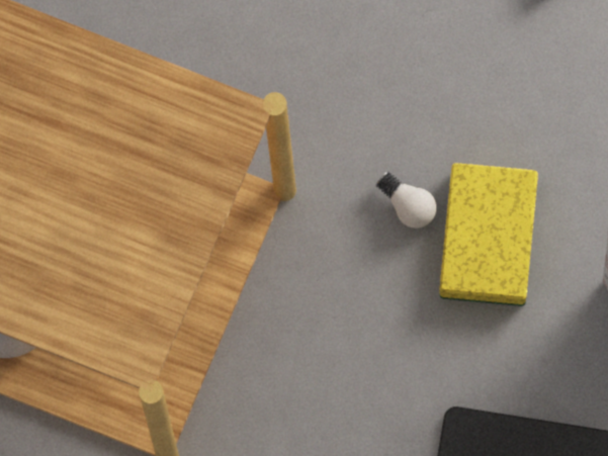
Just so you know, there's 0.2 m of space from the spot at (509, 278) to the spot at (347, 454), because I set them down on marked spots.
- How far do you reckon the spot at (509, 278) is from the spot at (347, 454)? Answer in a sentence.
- As the crow flies, the spot at (509, 278) to the spot at (347, 454) is 0.2 m.
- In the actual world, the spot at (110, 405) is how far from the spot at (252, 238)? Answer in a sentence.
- The vector from the spot at (110, 405) to the spot at (252, 238) has a length of 0.19 m.
